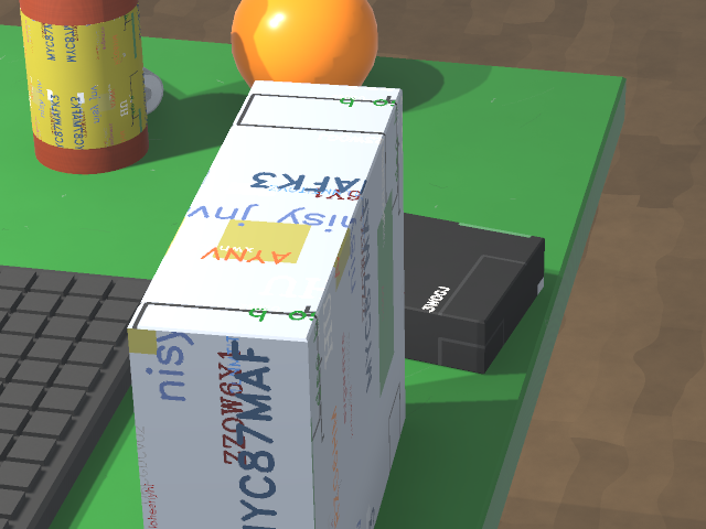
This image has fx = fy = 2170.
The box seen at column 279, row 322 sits 71 centimeters from the camera.
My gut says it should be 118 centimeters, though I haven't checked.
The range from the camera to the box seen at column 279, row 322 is 71 centimeters.
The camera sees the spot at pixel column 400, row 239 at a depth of 89.2 centimeters.
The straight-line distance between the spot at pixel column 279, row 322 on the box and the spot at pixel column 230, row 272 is 3.8 centimeters.
